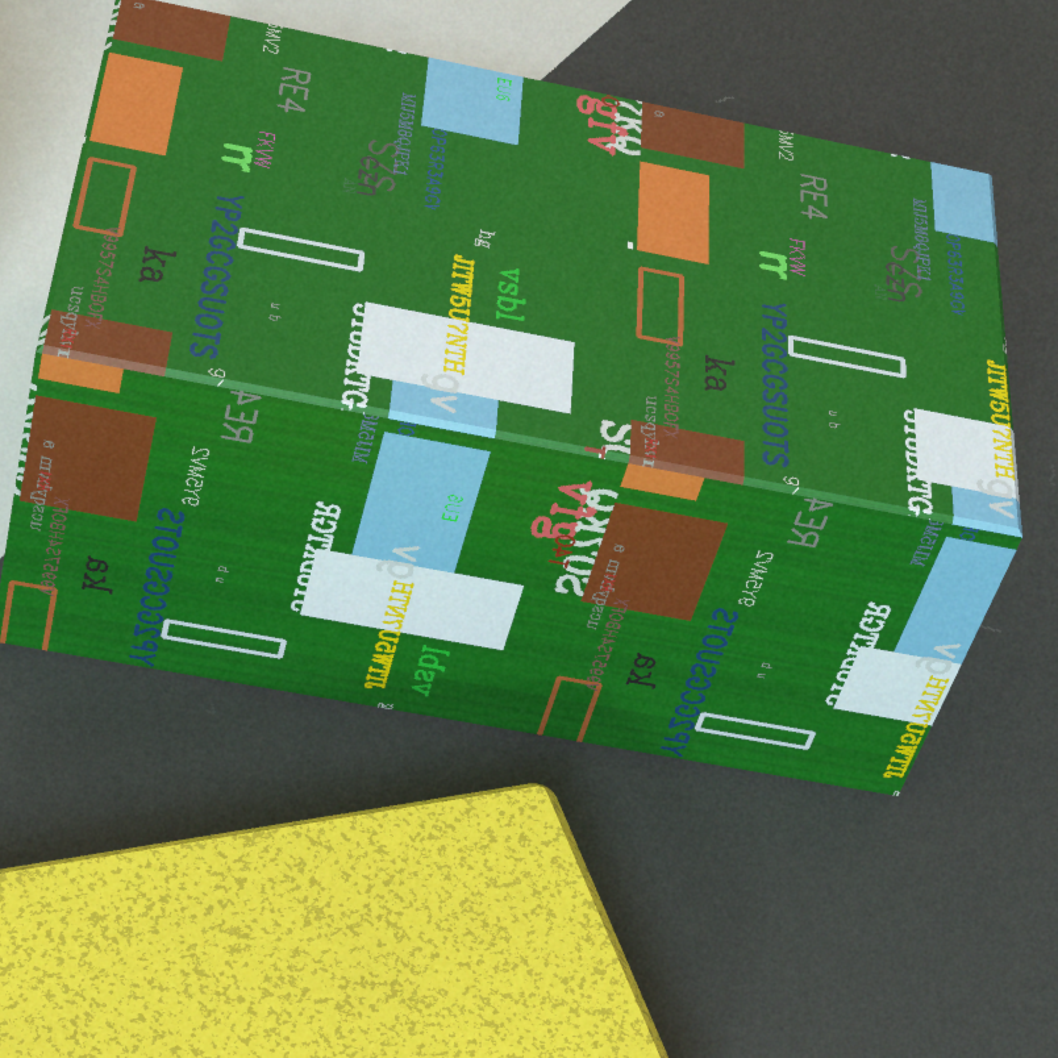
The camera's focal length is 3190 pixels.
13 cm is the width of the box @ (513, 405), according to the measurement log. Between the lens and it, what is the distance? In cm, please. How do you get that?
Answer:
Physical size ≈ 13.0 cm (given)
Edge pixels: (44, 315), (1015, 481)
Size in the image = sqrt((1015 - 44)^2 + (481 - 315)^2) = 985 px
Depth = focal length * physical size / size in the image = 3190 * 13.0 / 985 = 42.1 cm
